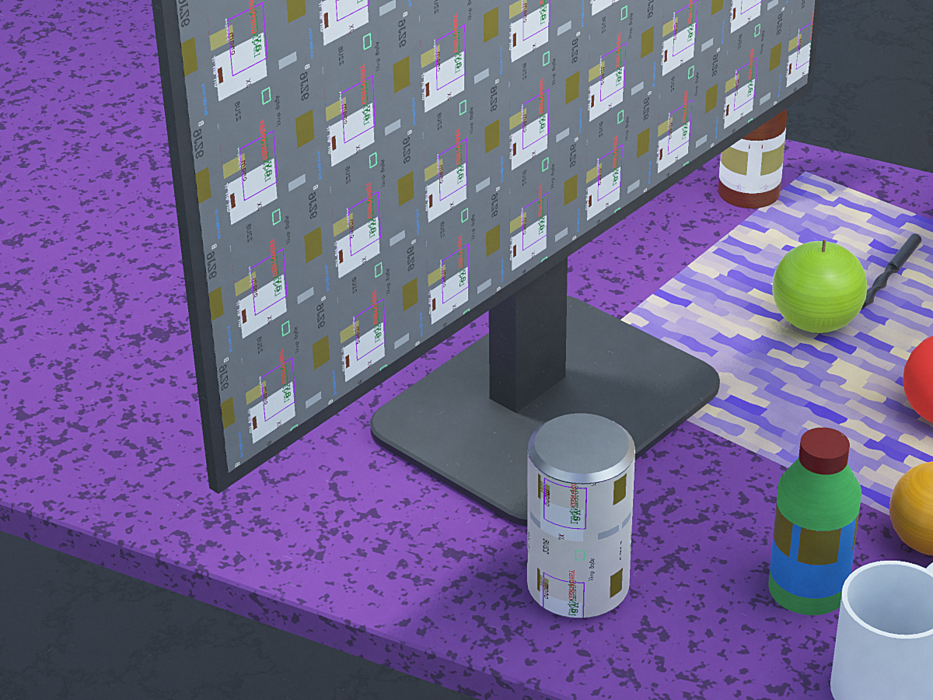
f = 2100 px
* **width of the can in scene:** 6 centimetres
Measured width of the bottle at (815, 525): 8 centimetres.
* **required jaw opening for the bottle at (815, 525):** 8 centimetres
